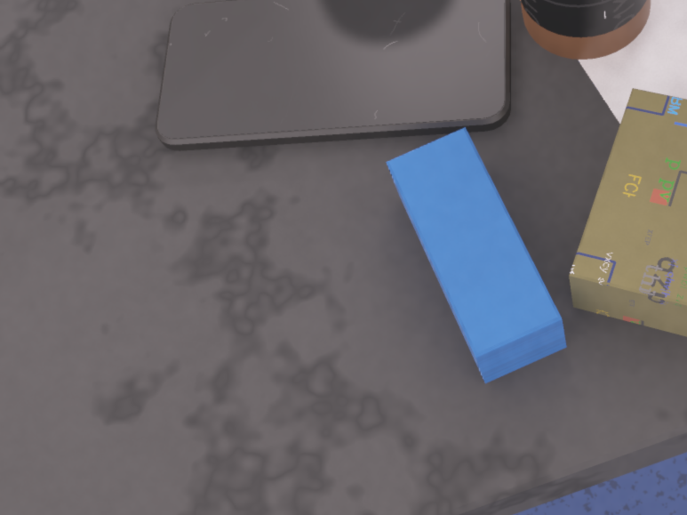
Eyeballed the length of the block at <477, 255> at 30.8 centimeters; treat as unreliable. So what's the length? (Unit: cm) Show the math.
Distance ≈ 42.3 cm
Opposite edges: (428, 143), (529, 363)
Span in the image = √((529 - 428)² + (363 - 143)²) = 242 px
Focal length ≈ 1150 px
True span = distance × span in the image / focal length = 42.3 × 242 / 1150 = 8.9 cm
